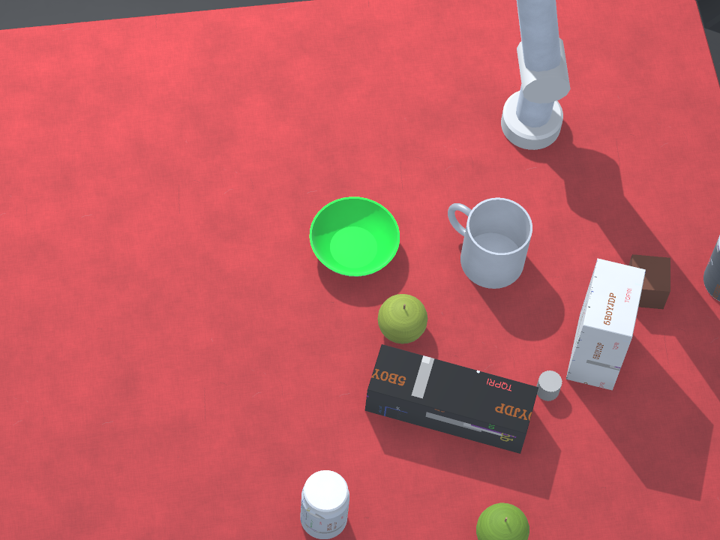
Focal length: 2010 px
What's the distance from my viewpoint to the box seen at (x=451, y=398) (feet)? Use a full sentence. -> Relative to the camera, the box seen at (x=451, y=398) sits at a depth of 8.6 feet.
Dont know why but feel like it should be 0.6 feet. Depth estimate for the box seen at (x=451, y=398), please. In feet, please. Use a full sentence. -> The box seen at (x=451, y=398) has a depth from the camera of 8.6 feet.
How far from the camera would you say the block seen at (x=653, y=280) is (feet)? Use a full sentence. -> Measured from the camera, the block seen at (x=653, y=280) is 8.9 feet away.
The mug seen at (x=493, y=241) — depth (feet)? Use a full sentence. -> Relative to the camera, the mug seen at (x=493, y=241) sits at a depth of 9.2 feet.
